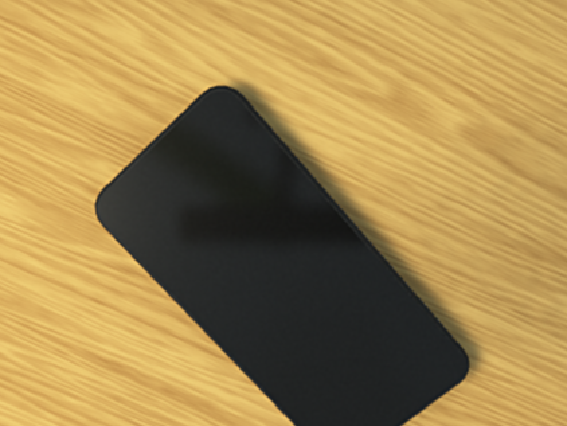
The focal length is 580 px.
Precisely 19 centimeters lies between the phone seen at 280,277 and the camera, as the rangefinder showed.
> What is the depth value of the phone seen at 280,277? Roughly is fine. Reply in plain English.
Depth: 19 centimeters.
